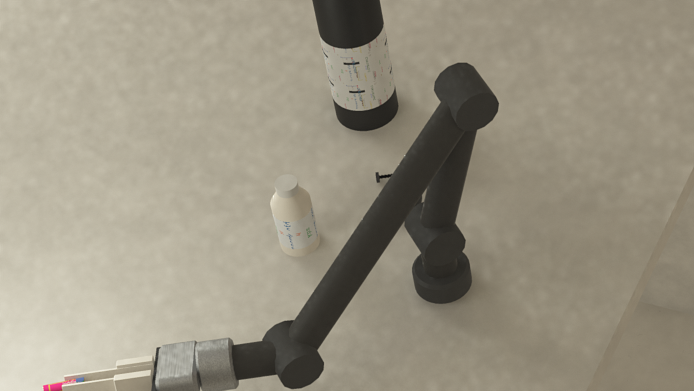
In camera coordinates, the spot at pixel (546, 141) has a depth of 2.79 m.
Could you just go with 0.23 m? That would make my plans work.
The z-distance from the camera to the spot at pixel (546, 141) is 2.79 m.
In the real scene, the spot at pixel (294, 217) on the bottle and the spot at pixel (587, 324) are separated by 0.4 m, point to point.
